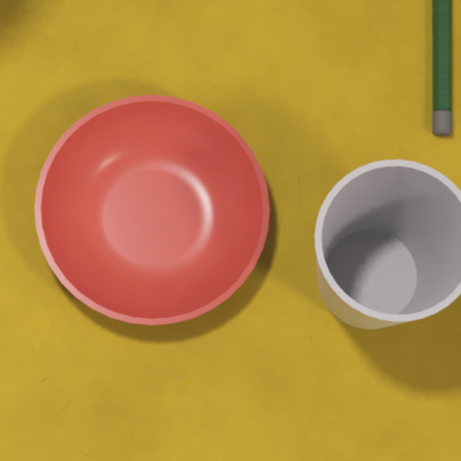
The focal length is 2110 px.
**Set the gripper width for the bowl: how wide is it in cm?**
~11 centimetres

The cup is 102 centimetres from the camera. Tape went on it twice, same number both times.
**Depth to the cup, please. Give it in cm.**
102 centimetres

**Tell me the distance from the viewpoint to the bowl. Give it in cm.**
~102 centimetres

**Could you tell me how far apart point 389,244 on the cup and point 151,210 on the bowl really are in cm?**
~12 centimetres

